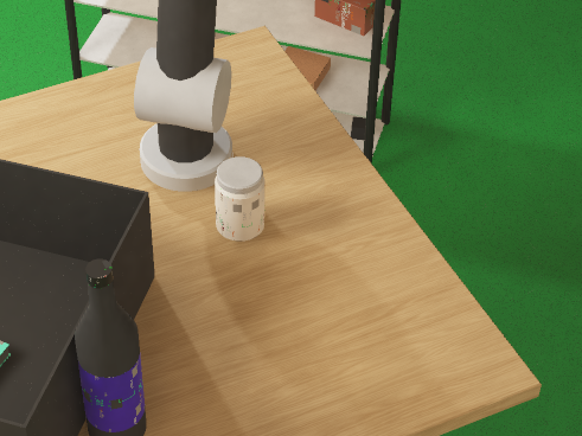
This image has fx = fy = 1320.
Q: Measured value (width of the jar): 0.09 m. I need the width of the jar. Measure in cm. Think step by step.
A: Real span = 9.0 cm (as stated)
So the width is 9.0 cm.
